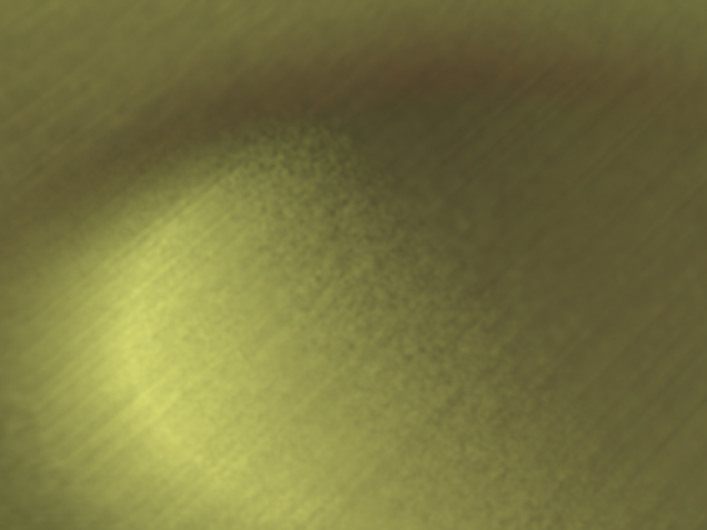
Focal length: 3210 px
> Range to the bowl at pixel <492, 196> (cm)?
Close to 34.1 centimetres.
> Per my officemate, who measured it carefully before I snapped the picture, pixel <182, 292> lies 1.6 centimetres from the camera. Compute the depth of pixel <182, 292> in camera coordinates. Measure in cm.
About 33 centimetres, going by the photo. Is 1.6 centimetres a typo?
